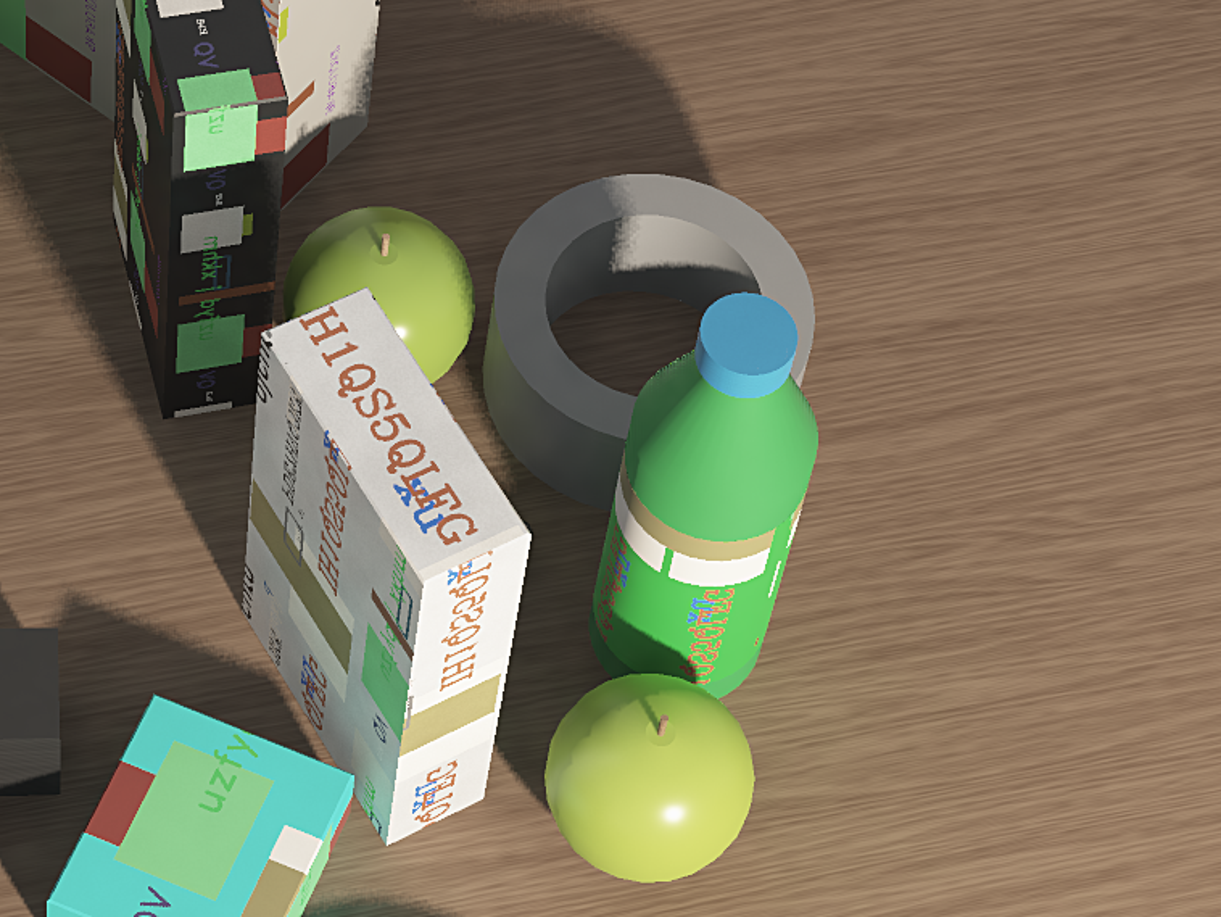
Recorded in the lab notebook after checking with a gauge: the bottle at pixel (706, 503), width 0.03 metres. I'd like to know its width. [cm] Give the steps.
Physical size ≈ 3.0 cm (your figure)
There's nothing to calculate: the width is 3.0 cm.
